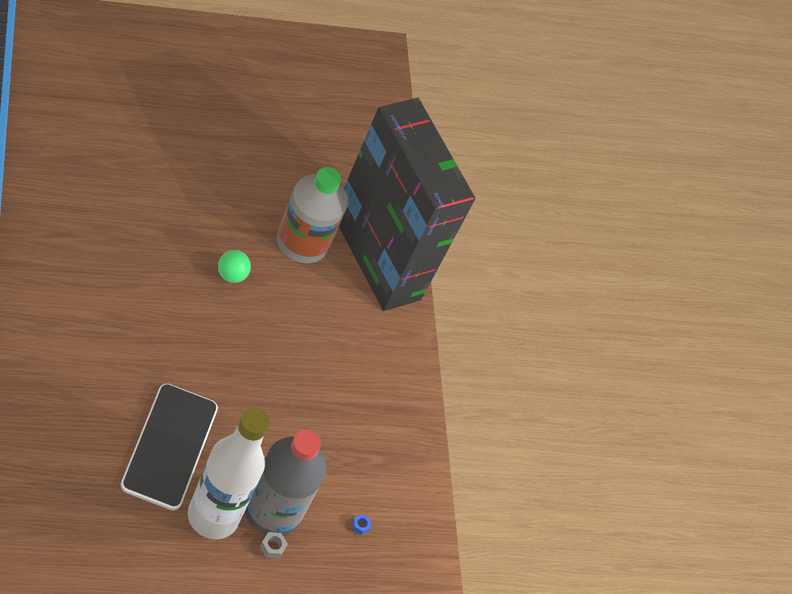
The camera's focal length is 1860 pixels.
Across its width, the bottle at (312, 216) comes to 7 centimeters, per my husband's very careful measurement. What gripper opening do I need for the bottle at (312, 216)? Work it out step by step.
Real size ≈ 7.0 cm (your figure)
Answer: 7.0 cm
